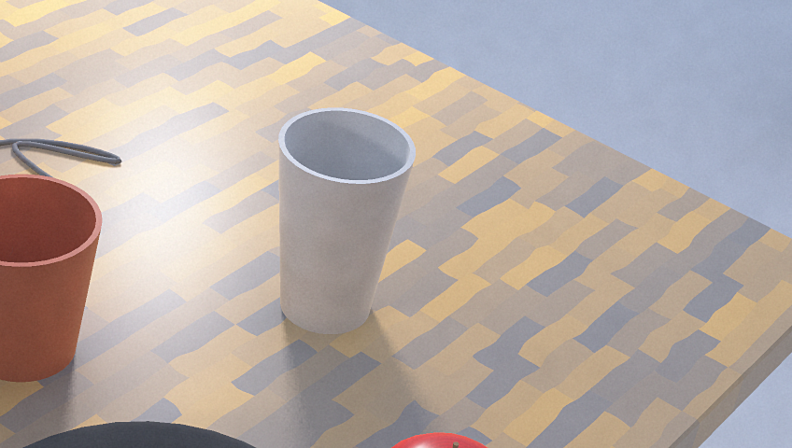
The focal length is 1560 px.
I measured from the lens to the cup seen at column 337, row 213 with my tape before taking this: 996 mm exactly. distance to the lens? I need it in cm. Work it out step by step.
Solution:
Depth ≈ 99.6 cm (from the question)
There's nothing to calculate: the depth is 99.6 cm.
